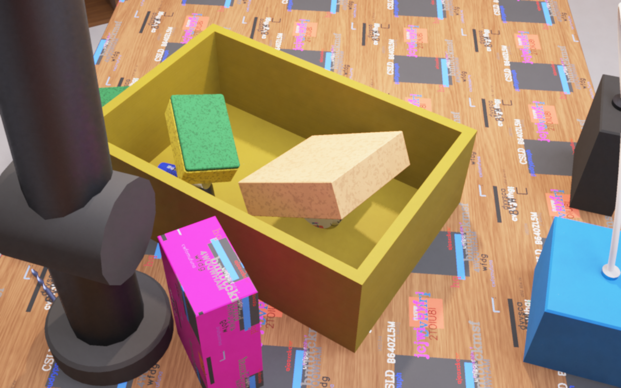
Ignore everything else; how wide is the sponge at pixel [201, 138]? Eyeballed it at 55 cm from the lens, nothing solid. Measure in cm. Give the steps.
Distance: about 85.7 cm
Endpoints: (171, 144), (232, 132)
Span in pixels = sqrt((232 - 171)^2 + (144 - 132)^2) = 62 px
Focal length: about 740 px
Actual span = distance * span in pixels / focal length = 85.7 * 62 / 740 = 7.2 cm
